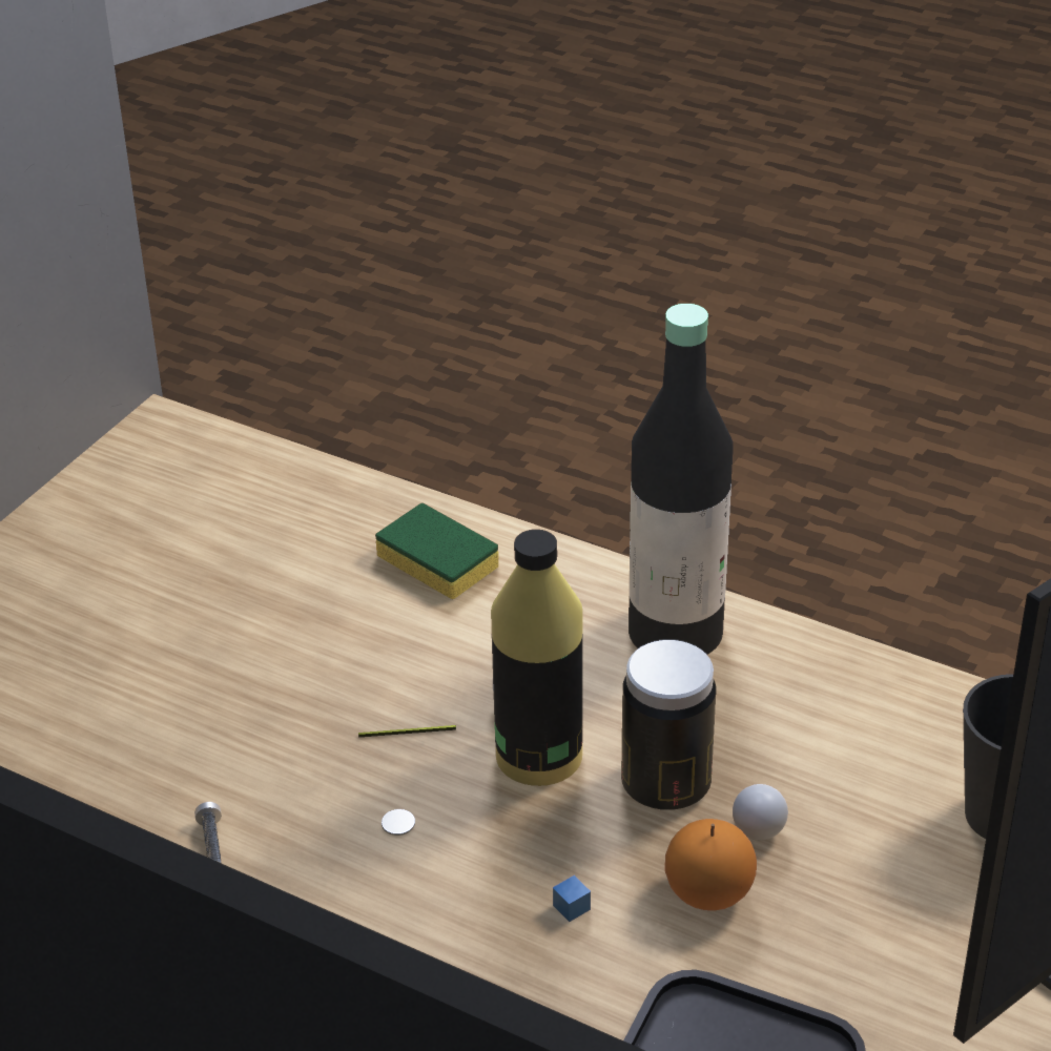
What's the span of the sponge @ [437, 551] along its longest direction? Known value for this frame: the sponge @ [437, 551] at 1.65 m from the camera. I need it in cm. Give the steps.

Distance from the camera = 165.0 cm (given)
Endpoints: (391, 523), (484, 577)
Size in pixels = √((484 - 391)² + (577 - 523)²) = 108 px
Focal length ≈ 2190 px
True size = distance from the camera · size in pixels / focal length = 165.0 · 108 / 2190 = 8.1 cm
